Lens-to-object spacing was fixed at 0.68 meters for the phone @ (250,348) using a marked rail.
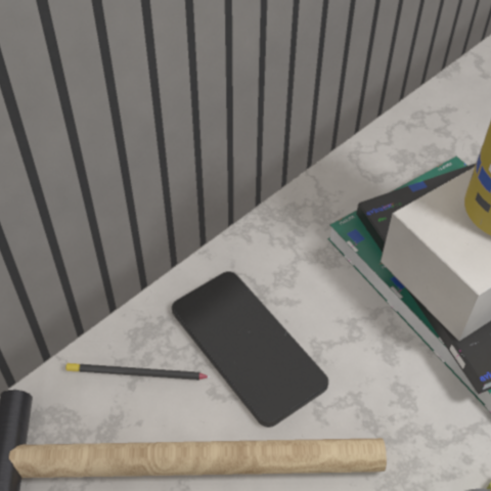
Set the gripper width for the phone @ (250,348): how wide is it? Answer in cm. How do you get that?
Depth ~ 68.0 cm, as given
Endpoints: (218, 371), (279, 322)
Size in the image = sqrt((279 - 218)**2 + (371 - 322)**2) = 78 px
Focal length ~ 800 px
True size = depth * size in the image / focal length = 68.0 * 78 / 800 = 6.6 cm
